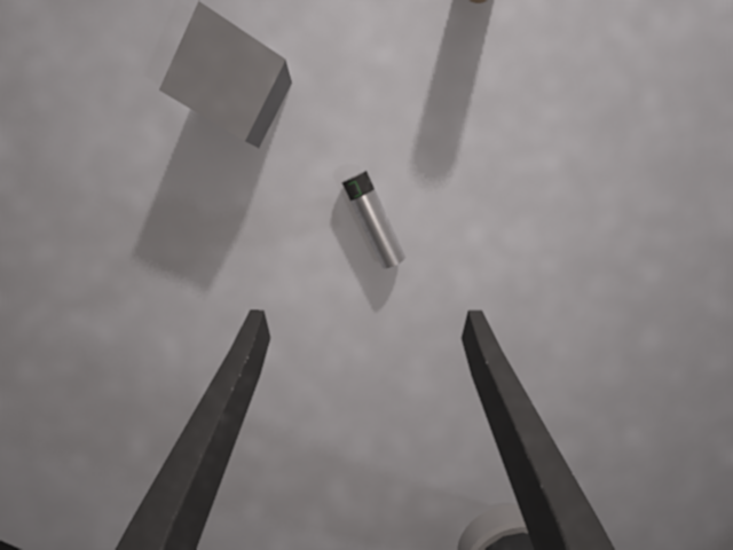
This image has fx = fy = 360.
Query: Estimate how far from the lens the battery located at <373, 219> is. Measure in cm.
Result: 23.4
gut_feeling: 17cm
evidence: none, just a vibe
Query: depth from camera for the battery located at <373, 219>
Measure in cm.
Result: 23.4
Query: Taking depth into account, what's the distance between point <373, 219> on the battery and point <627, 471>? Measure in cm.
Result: 35.2
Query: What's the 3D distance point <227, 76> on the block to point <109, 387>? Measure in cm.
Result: 23
